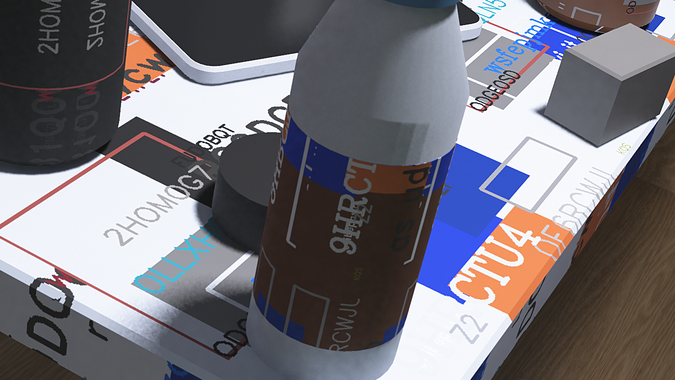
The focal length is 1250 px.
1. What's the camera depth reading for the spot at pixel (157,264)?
Estimated at 394 mm.
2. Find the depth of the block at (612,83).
I'd estimate 493 mm.
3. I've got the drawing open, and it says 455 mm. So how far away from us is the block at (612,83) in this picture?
The camera is 455 mm from the block at (612,83).
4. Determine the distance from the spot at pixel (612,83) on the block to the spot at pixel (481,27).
It comes to 85 mm.
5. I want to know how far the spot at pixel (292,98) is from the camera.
It's 303 mm away.
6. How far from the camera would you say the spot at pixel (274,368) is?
The camera is 335 mm from the spot at pixel (274,368).
